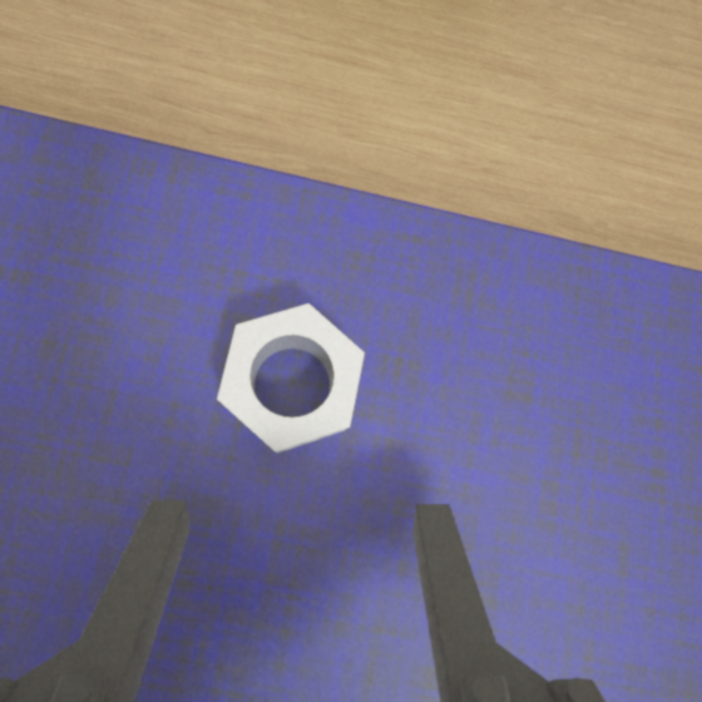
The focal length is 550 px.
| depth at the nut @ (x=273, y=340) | 5.4 in |
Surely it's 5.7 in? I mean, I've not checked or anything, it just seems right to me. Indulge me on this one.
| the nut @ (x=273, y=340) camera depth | 5.4 in |
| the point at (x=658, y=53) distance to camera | 47.4 in |
